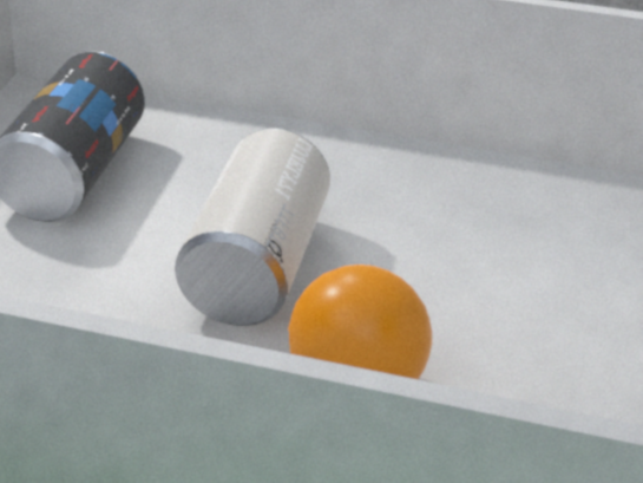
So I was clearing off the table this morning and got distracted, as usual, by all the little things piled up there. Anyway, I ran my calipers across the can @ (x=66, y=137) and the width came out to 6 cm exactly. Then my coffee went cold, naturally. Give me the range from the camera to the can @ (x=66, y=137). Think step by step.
True size ≈ 6.0 cm (given)
Edge pixels: (30, 103), (104, 168)
Size in pixels = √((104 − 30)² + (168 − 103)²) = 98 px
Focal length ≈ 1150 px
Distance from the camera = focal length × true size ÷ size in pixels = 1150 × 6.0 ÷ 98 = 70.4 cm
